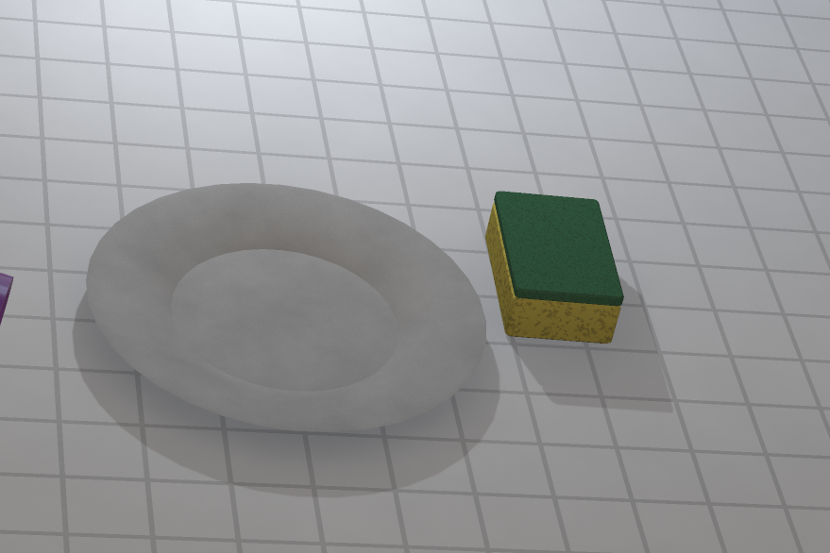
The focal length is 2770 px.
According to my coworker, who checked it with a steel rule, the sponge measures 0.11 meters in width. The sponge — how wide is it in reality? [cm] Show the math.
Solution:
True span = 11.0 cm (your figure)
Answer: 11.0 cm
